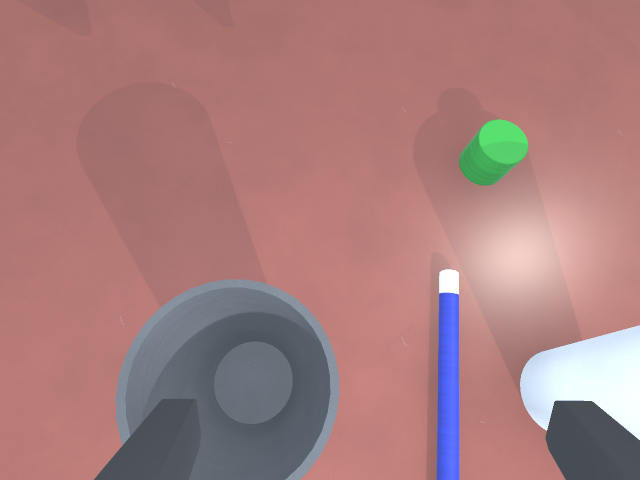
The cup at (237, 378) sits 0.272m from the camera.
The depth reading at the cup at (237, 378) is 0.272m.
